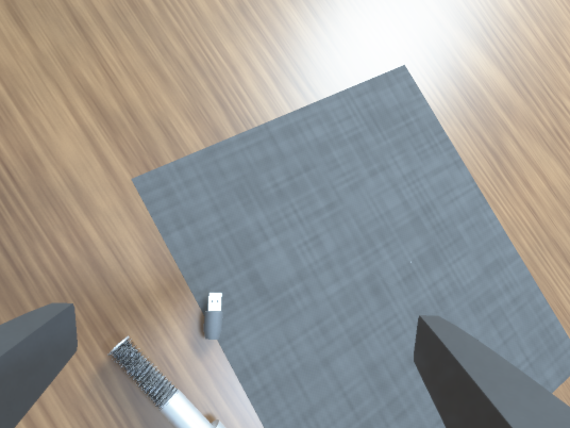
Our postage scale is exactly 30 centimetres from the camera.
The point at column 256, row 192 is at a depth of 30.6 centimetres.
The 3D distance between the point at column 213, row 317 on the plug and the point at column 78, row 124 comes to 16.2 centimetres.
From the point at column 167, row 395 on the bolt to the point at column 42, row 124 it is 19.6 centimetres.
